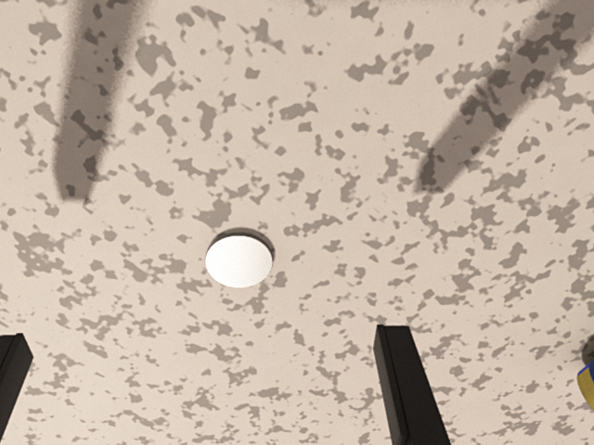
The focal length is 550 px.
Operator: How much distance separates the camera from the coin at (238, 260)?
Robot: Approximately 16.6 centimetres.
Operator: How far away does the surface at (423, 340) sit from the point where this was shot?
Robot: Approximately 19.4 centimetres.
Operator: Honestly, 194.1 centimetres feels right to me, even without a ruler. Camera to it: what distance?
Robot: Approximately 19.4 centimetres.
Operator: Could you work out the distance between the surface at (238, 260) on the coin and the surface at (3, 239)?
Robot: Approximately 7 centimetres.
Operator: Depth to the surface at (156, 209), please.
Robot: Approximately 15.6 centimetres.
